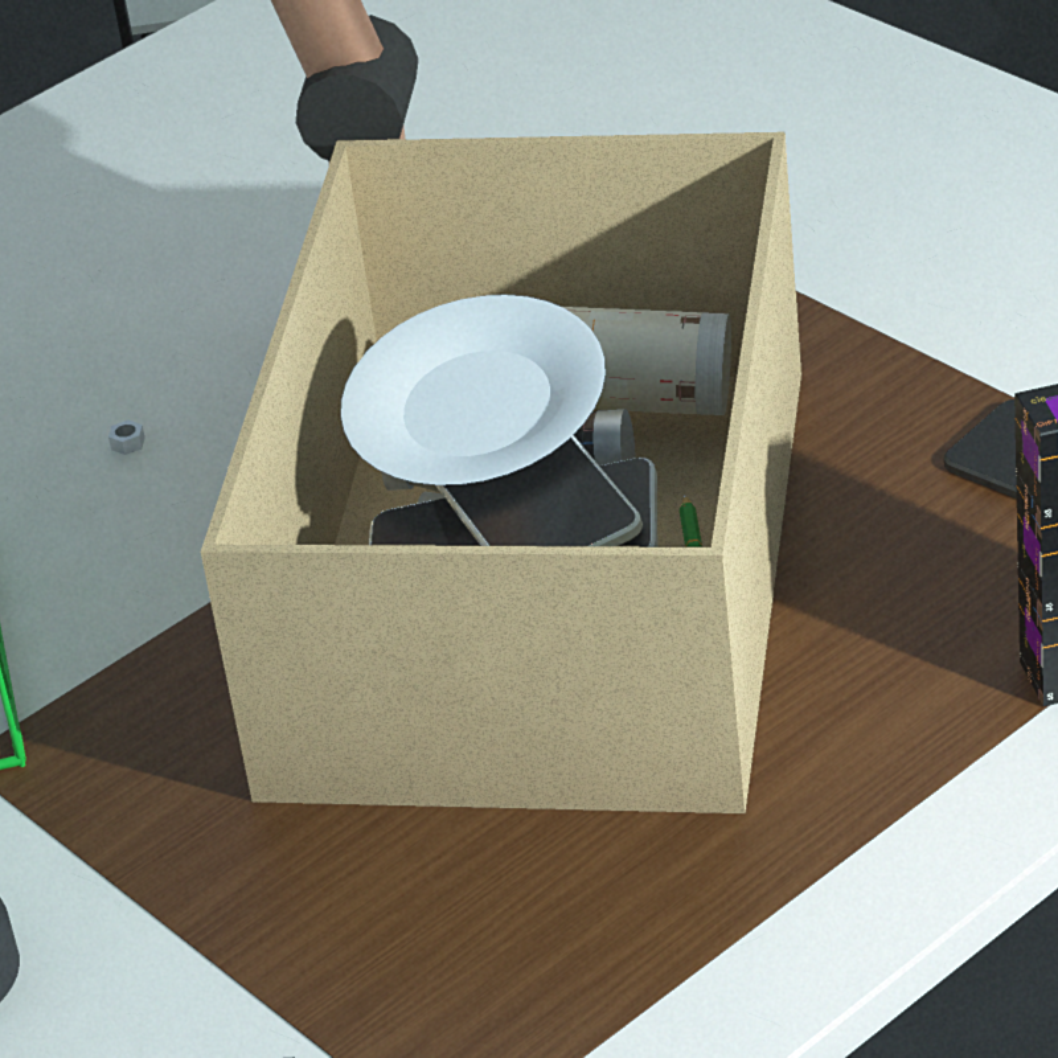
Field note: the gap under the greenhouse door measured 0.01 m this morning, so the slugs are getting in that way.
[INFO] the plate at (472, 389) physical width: 0.14 m
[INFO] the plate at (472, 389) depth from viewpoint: 1.86 m
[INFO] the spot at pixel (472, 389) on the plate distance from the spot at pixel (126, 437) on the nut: 0.29 m
